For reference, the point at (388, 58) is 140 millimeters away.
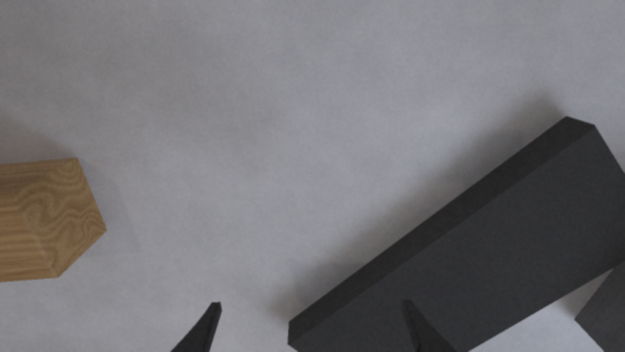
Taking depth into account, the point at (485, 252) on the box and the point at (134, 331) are 214 millimeters apart.
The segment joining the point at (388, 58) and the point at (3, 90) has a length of 172 millimeters.
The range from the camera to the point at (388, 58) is 140 millimeters.
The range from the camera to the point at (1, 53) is 137 millimeters.
